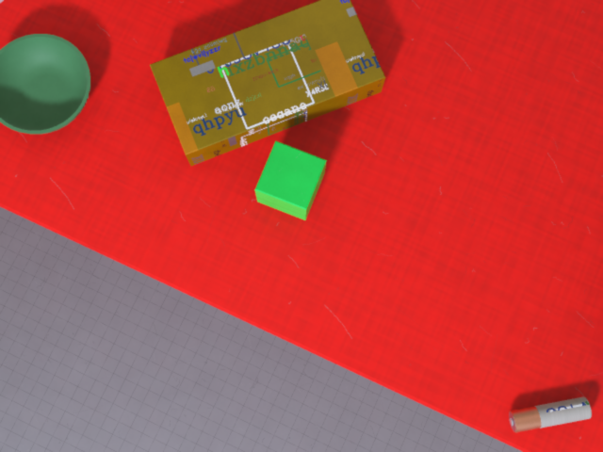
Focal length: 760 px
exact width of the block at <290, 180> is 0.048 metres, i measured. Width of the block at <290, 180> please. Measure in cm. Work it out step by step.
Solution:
Real span = 4.8 cm (your figure)
So the width is 4.8 cm.
